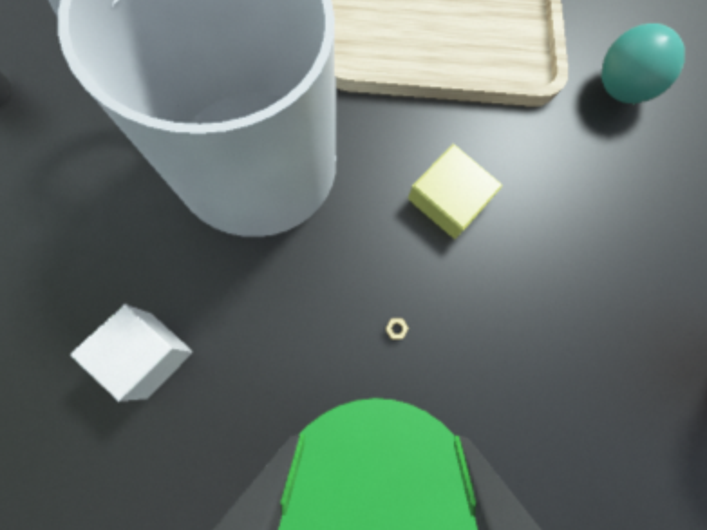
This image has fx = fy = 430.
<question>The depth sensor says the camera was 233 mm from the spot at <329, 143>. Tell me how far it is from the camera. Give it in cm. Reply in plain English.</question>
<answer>The depth is 23.3 cm.</answer>
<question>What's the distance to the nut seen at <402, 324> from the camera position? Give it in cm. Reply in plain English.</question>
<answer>That's 25.6 cm.</answer>
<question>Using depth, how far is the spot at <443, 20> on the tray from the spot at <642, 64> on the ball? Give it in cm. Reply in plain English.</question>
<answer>It comes to 13.9 cm.</answer>
